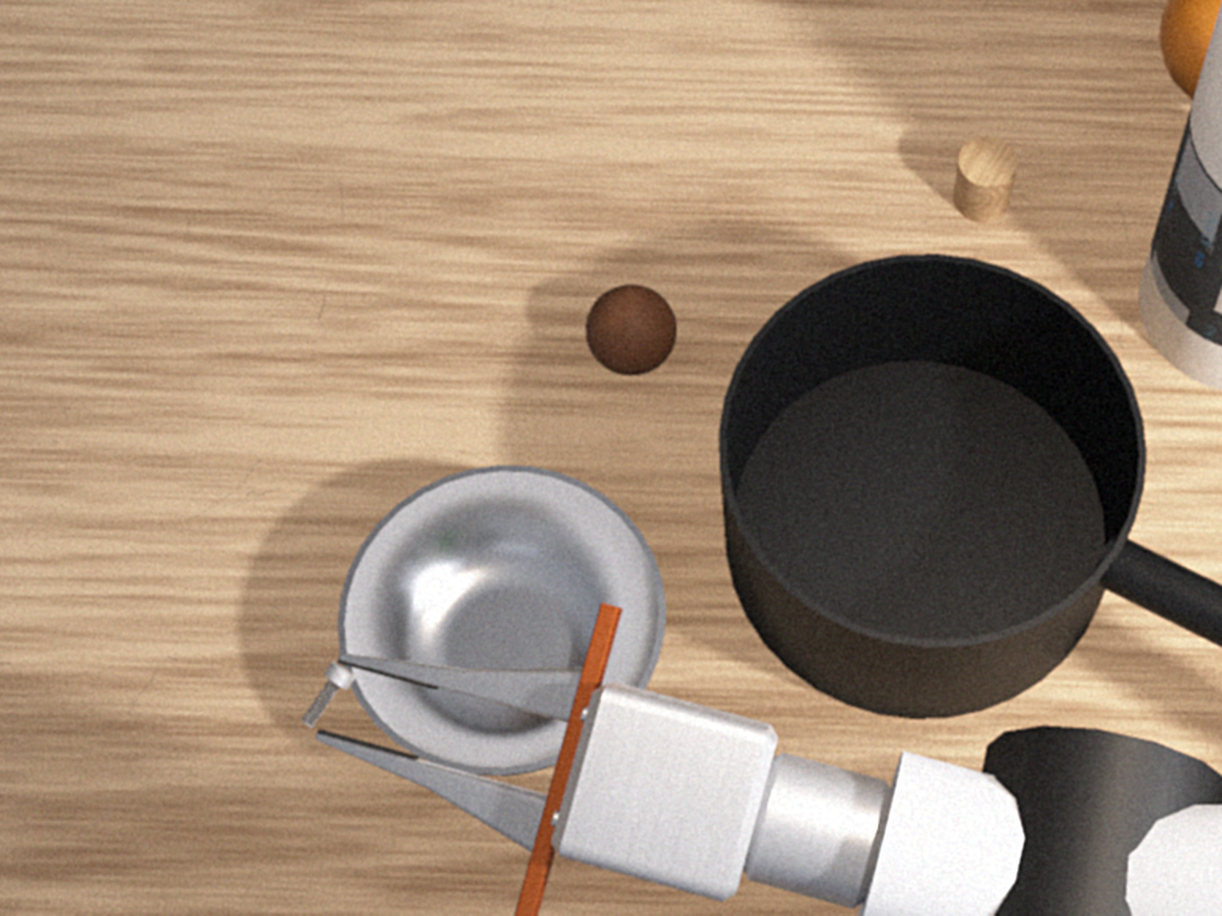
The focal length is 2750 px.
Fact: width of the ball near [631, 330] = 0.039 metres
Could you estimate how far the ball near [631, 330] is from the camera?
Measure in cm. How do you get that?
Actual span ≈ 3.9 cm, as given
Endpoints: (585, 329), (675, 329)
Span in the image = 675 − 585 = 90 px
Depth = focal length × actual span / span in the image = 2750 × 3.9 / 90 = 119.2 cm
